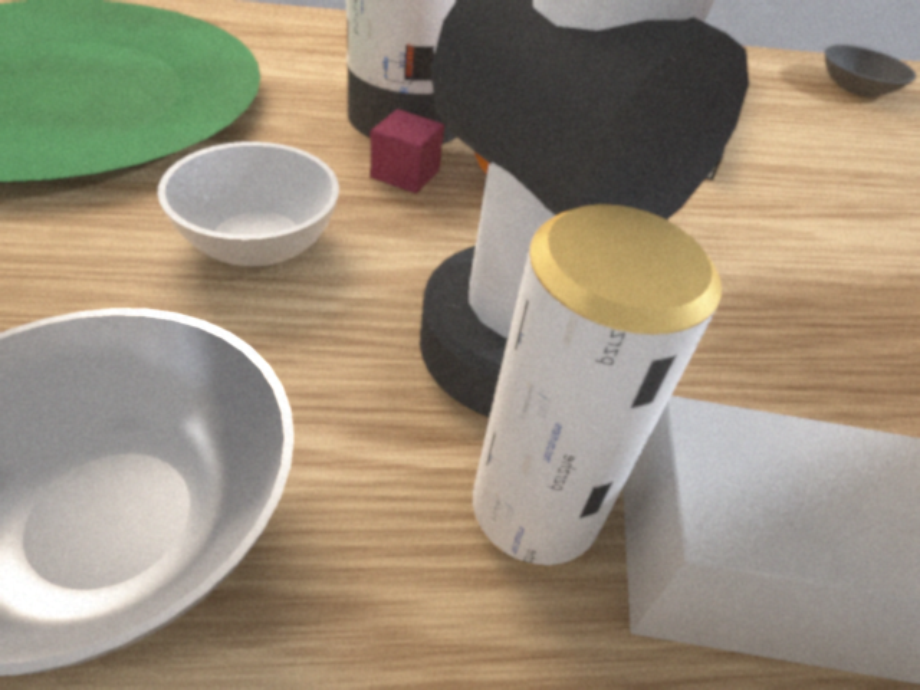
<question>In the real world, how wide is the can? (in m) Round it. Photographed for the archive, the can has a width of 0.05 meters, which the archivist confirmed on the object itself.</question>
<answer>0.05 meters</answer>
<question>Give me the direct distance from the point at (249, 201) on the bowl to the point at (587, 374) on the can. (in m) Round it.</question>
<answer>0.28 meters</answer>
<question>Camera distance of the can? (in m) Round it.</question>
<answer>0.18 meters</answer>
